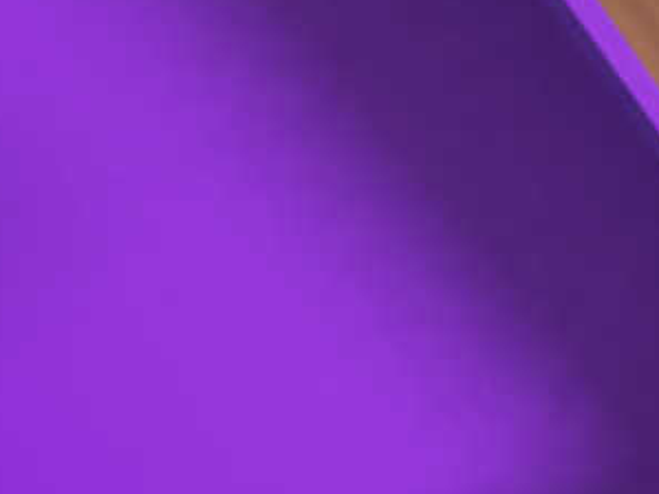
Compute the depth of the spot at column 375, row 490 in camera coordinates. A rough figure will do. About 26 cm.
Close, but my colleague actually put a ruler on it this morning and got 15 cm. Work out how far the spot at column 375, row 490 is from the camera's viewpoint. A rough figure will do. The depth is 15 cm.
